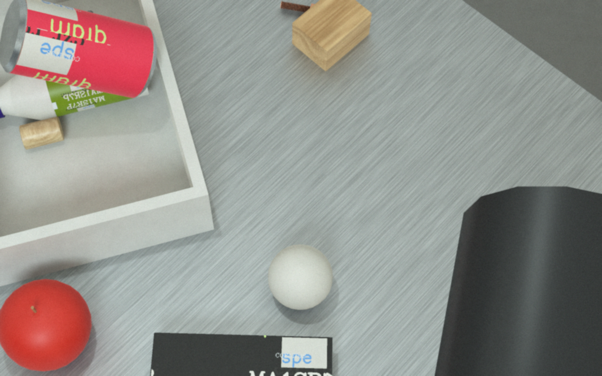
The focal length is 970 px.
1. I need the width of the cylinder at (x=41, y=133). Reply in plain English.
The physical width of the cylinder at (x=41, y=133) comes out to 0.02 m.
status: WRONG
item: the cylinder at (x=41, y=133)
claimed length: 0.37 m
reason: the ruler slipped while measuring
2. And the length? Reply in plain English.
The overall length of the cylinder at (x=41, y=133) works out to 0.04 m.
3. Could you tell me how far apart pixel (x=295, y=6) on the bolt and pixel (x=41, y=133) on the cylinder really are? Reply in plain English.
Measured in 3D, the distance from pixel (x=295, y=6) on the bolt to pixel (x=41, y=133) on the cylinder is 0.29 m.
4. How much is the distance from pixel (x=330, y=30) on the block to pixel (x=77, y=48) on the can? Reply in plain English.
The Euclidean distance from pixel (x=330, y=30) on the block to pixel (x=77, y=48) on the can measures 0.26 m.
